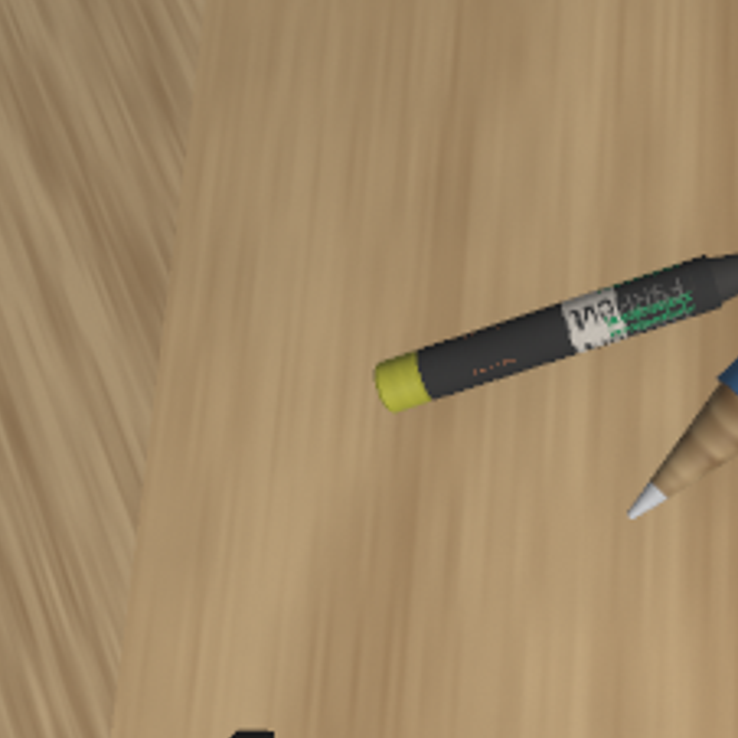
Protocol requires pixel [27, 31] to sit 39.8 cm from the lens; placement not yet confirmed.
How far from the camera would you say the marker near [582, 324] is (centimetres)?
The range from the camera to the marker near [582, 324] is 24.5 cm.
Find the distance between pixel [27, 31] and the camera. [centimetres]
The distance between the lens and pixel [27, 31] is 33.3 cm.
